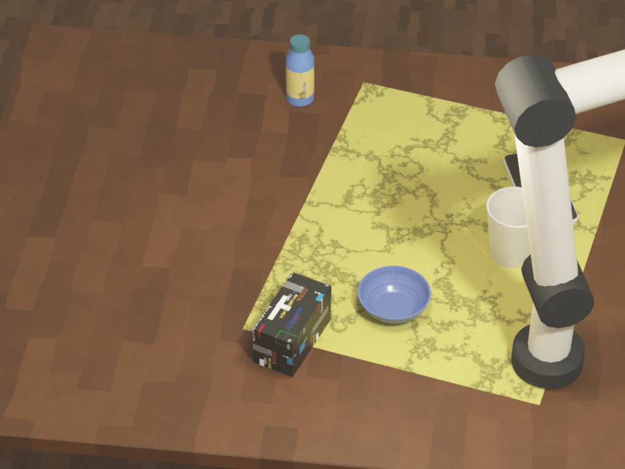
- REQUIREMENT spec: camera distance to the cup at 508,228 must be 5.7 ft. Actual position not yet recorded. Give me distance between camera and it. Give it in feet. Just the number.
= 8.5
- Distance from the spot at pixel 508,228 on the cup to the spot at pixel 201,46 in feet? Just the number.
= 2.3
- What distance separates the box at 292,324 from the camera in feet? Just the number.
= 8.1
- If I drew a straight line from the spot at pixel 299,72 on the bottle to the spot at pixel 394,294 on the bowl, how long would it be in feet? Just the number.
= 1.4
